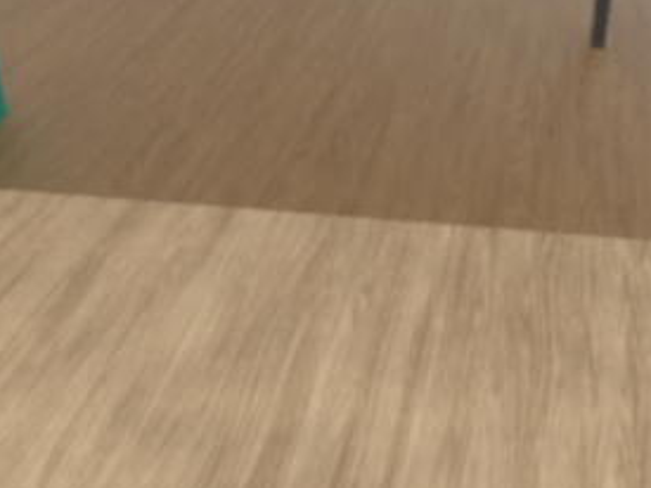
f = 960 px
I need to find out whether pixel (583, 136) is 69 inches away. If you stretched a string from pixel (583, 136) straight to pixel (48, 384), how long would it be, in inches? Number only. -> 92.9
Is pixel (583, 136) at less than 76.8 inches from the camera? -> No
